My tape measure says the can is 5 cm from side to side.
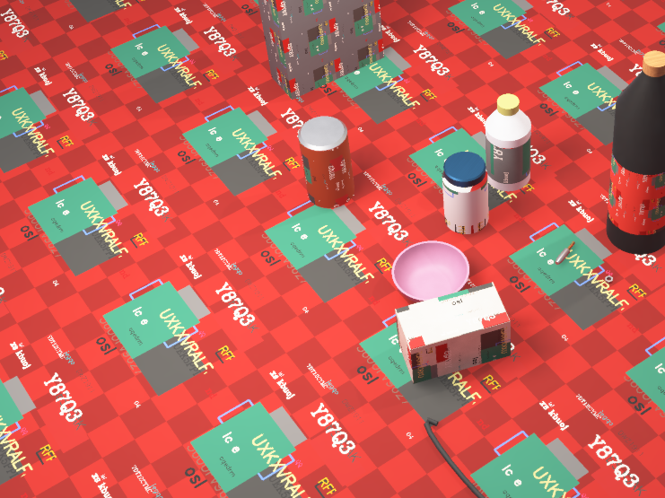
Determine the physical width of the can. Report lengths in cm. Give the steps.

True size = 5.0 cm (your figure)
There's nothing to calculate: the width is 5.0 cm.
